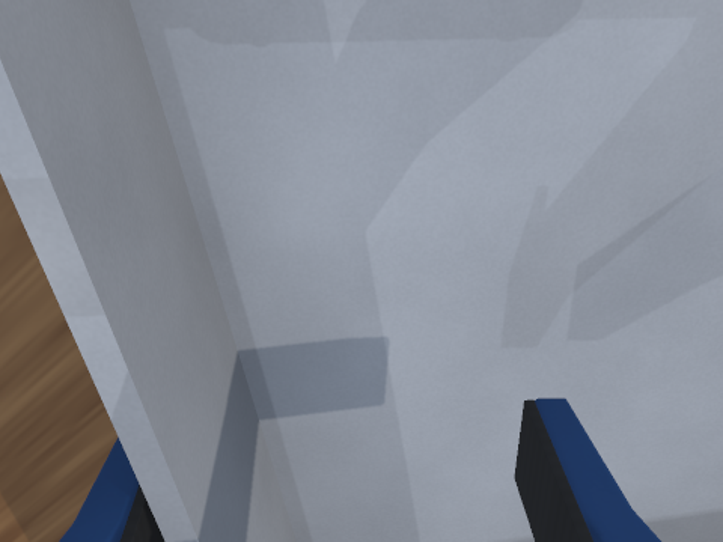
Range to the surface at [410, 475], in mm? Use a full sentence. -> The depth at the surface at [410, 475] is 173 mm.
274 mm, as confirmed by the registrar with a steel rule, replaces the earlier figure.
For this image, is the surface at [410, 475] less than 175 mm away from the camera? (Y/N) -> N.
